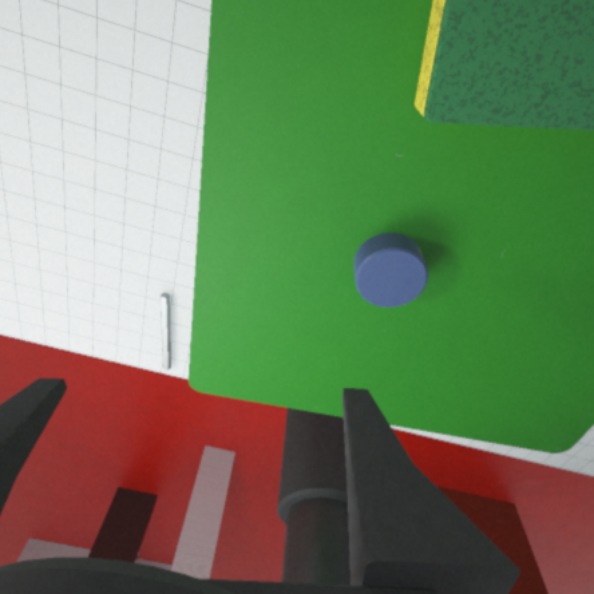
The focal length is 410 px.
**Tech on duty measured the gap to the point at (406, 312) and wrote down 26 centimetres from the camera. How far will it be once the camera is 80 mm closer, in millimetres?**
That comes to 180 mm.

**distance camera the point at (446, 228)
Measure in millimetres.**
The depth is 224 mm.

